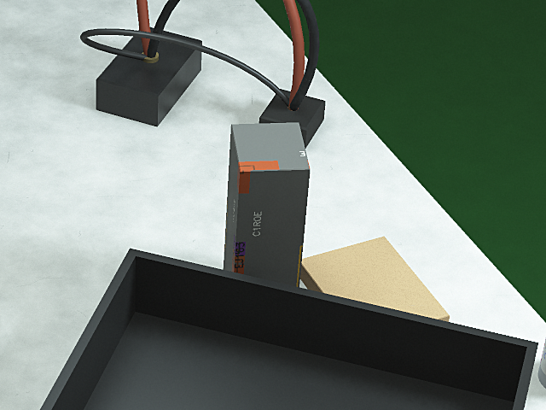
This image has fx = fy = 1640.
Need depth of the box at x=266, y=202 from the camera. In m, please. 1.53 m or so.
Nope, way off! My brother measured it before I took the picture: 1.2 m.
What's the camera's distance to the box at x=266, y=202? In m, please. According to the information above, 1.2 m.
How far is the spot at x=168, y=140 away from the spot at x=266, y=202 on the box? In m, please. I get 0.27 m.
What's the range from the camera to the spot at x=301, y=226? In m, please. 1.22 m from the camera.
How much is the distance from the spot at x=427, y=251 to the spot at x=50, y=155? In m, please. Straight line: 0.34 m.
